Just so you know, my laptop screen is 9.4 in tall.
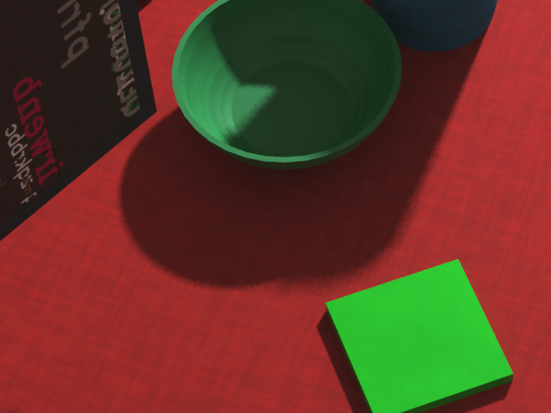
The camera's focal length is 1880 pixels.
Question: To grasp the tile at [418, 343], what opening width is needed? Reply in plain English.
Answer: That'd be about 2.6 in.

